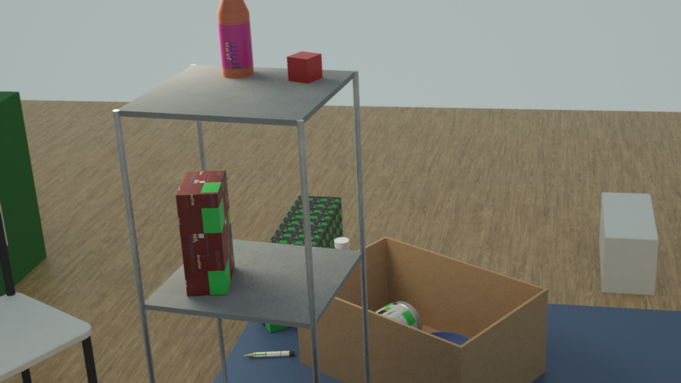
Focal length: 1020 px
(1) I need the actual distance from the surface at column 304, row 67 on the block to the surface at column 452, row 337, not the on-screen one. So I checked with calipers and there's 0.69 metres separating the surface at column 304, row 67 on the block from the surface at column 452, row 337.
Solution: 0.69 metres.
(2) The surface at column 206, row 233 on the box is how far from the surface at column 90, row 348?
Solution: ~1.71 metres.
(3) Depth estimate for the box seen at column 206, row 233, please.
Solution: ~1.5 metres.
